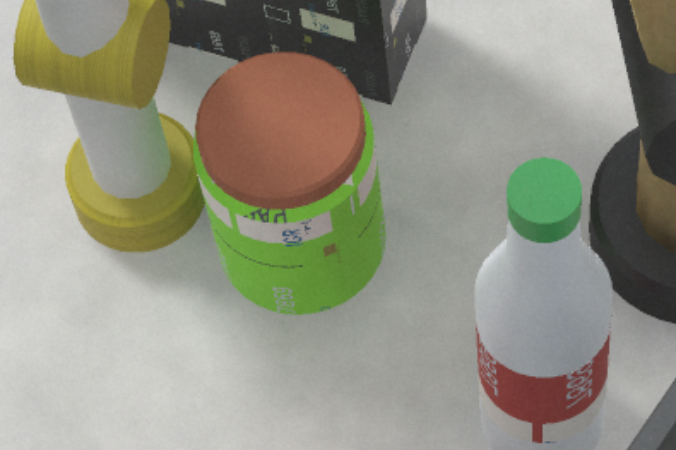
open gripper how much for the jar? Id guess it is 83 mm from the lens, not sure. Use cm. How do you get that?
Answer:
Depth ≈ 107.9 cm
Opposite edges: (205, 204), (376, 161)
Span in pixels = √((376 − 205)² + (204 − 161)²) = 176 px
Focal length ≈ 2320 px
Actual span = depth × span in pixels ÷ focal length = 107.9 × 176 ÷ 2320 = 8.2 cm
